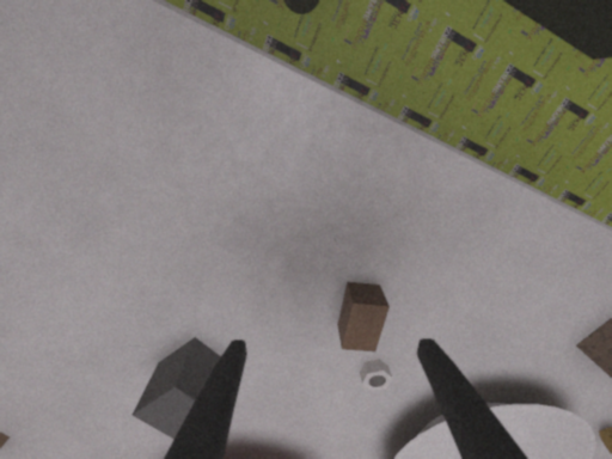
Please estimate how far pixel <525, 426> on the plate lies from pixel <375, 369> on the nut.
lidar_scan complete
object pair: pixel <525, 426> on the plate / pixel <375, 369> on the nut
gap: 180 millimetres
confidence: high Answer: 180 millimetres
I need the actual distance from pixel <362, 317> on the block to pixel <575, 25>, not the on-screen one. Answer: ~976 millimetres
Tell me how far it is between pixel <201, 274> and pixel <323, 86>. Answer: ~142 millimetres
